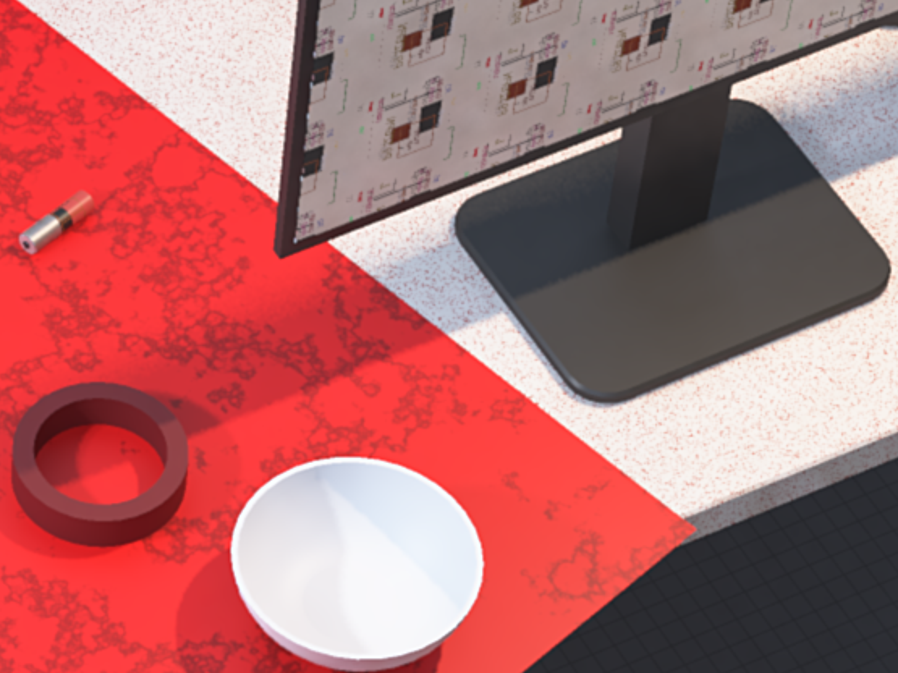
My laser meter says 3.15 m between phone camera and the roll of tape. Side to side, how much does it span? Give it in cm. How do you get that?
Depth ≈ 315.0 cm (given)
Opposite edges: (12, 464), (186, 464)
Apparent span = 186 - 12 = 174 px
Focal length ≈ 5320 px
True span = depth * apparent span / focal length = 315.0 * 174 / 5320 = 10.3 cm
